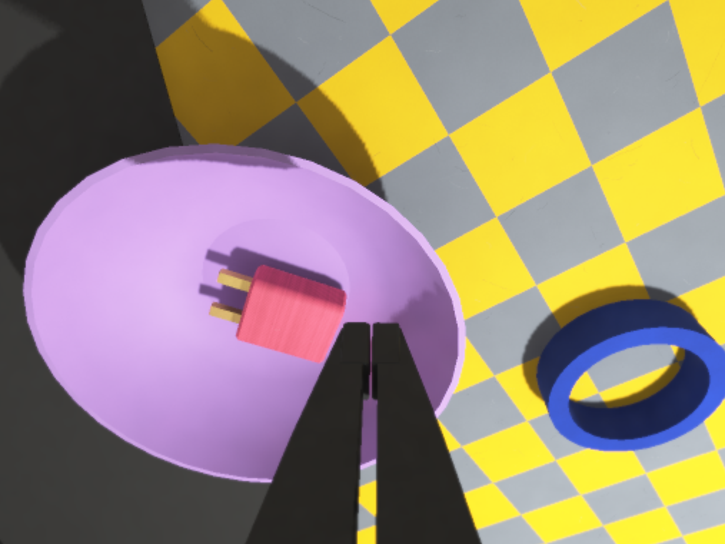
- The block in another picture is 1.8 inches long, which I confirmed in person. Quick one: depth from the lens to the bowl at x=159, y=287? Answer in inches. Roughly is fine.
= 9
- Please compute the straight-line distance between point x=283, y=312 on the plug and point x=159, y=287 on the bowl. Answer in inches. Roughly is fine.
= 3
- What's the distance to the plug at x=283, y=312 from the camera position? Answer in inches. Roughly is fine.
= 9
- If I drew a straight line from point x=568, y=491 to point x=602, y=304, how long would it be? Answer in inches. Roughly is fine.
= 7
